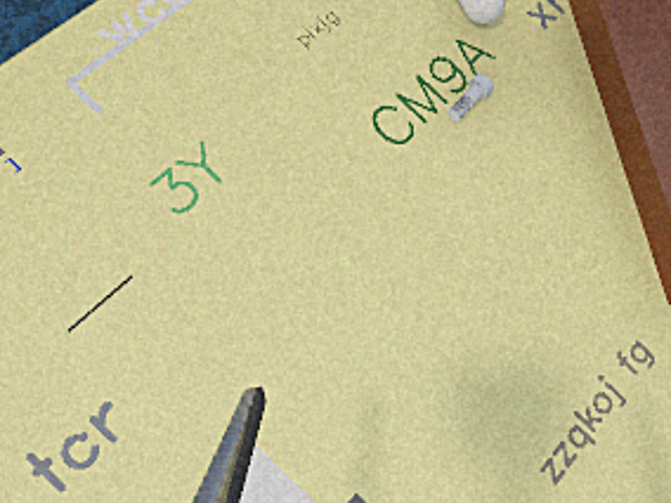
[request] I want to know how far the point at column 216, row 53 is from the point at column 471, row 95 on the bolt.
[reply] approx. 131 millimetres
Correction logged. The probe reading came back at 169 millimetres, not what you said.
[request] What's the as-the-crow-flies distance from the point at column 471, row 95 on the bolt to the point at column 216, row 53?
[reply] 169 millimetres
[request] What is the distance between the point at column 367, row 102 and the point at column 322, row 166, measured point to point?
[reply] approx. 55 millimetres
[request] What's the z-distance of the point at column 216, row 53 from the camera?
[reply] approx. 465 millimetres
